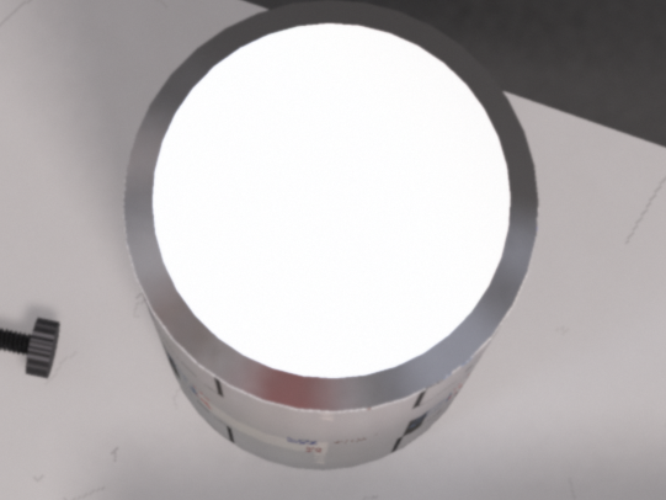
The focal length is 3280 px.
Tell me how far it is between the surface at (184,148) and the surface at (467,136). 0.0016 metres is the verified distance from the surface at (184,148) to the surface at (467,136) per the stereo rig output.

It looks closer to 0.036 metres, so I'd double-check that 0.0016 metres.

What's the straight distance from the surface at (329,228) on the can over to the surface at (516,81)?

0.133 metres

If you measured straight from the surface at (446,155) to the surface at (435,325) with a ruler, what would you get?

0.022 metres

